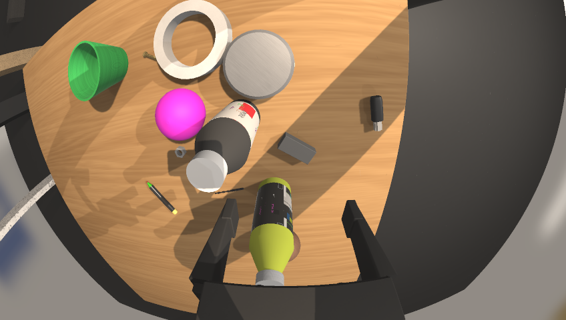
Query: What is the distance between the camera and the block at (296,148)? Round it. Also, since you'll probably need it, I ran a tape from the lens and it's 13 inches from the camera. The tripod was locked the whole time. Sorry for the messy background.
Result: You said it's 13 inches.
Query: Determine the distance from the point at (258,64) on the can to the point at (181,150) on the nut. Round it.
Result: I get 8 inches.
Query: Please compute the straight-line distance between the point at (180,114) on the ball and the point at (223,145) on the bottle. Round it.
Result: I get 4 inches.
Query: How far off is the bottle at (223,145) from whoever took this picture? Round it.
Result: It's 7 inches away.
